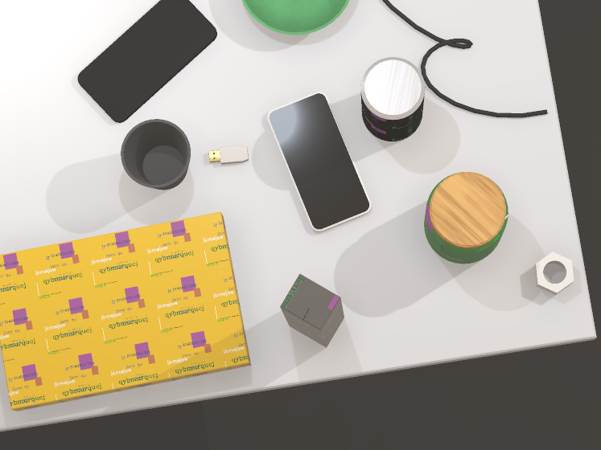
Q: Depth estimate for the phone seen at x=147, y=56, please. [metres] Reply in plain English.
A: Approximately 2.05 m.
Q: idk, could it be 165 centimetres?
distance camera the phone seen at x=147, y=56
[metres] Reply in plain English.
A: The phone seen at x=147, y=56 sits about 2.05 m away.
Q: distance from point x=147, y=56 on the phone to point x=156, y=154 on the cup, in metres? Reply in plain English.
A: It's about 0.11 m.
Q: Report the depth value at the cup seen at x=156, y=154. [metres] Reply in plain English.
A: Depth: 2.04 m.
